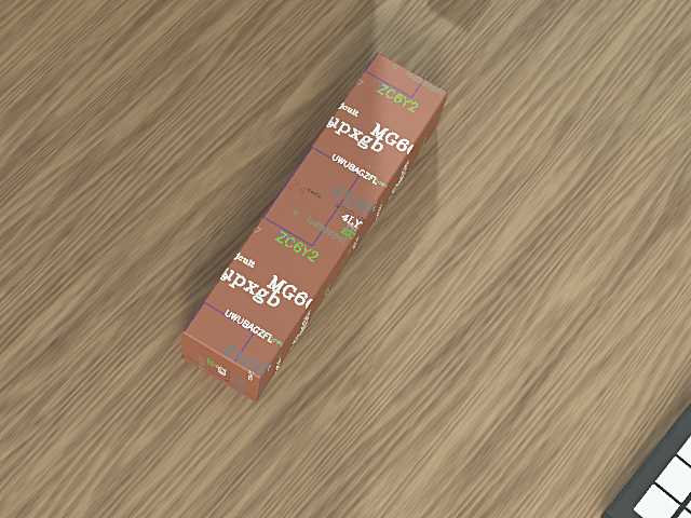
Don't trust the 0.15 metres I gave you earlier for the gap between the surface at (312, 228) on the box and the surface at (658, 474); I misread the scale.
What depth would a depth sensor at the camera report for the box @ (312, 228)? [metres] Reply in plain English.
0.73 metres.
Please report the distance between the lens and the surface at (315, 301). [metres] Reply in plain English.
Roughly 0.74 metres from the viewpoint.
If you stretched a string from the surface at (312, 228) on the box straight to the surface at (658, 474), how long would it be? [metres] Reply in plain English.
Estimated: 0.21 metres.
